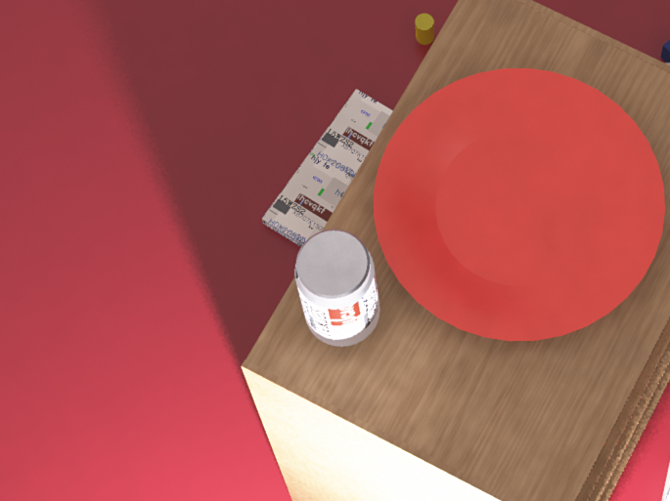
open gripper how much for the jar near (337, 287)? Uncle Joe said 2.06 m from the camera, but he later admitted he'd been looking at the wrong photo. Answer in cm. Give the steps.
Depth ≈ 163.1 cm
Opposite edges: (299, 293), (376, 282)
Size in pixels = √((376 − 299)² + (293 − 282)²) = 78 px
Focal length ≈ 2090 px
True size = depth × size in pixels ÷ focal length = 163.1 × 78 ÷ 2090 = 6.1 cm
